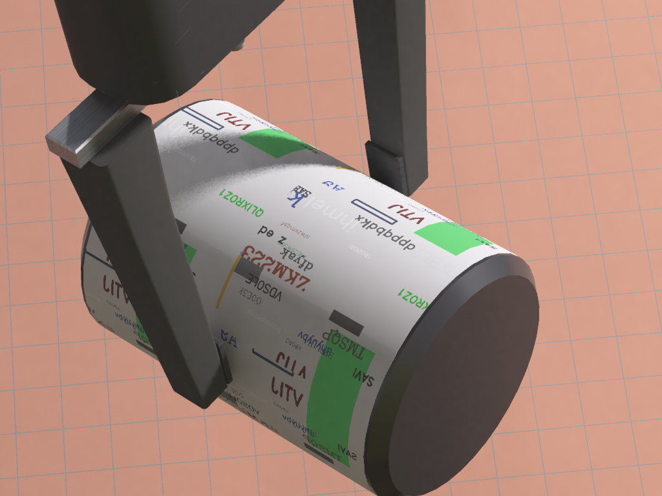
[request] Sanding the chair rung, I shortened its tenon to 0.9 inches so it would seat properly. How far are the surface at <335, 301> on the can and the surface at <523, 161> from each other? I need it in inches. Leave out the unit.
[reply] 16.1
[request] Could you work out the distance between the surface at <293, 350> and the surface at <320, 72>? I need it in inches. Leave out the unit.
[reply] 16.7
